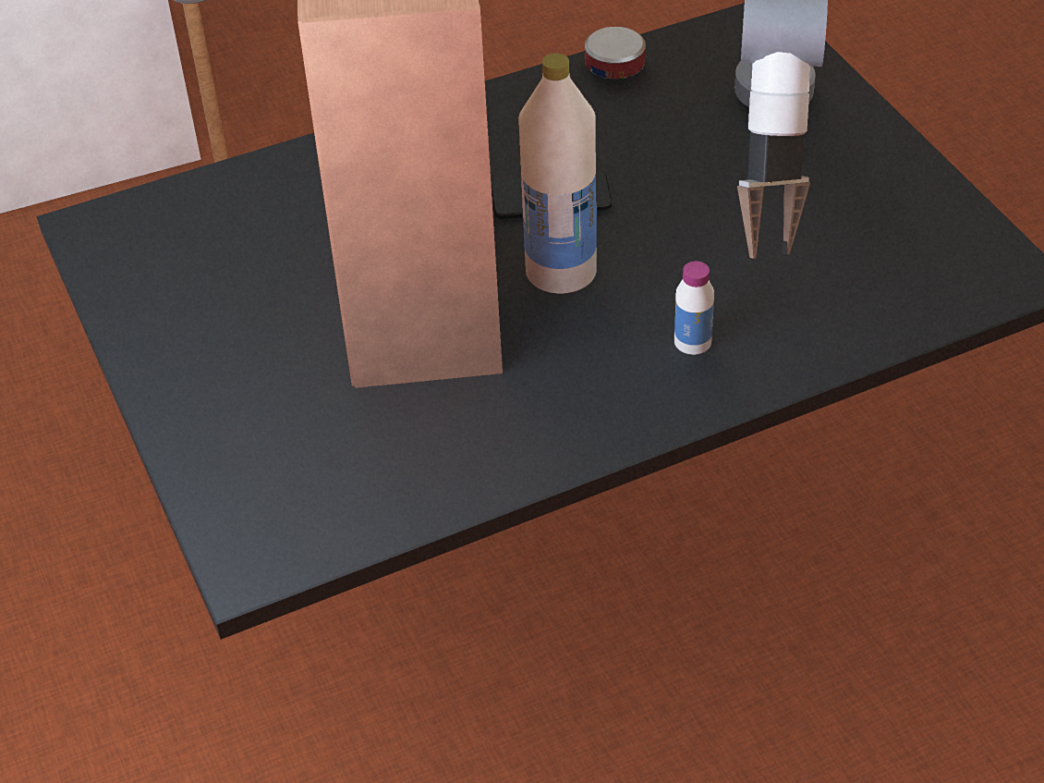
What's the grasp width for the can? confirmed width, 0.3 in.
It looks closer to 0.3 feet, so I'd double-check that 0.3 in.
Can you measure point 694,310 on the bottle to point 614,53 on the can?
Approx. 1.9 feet
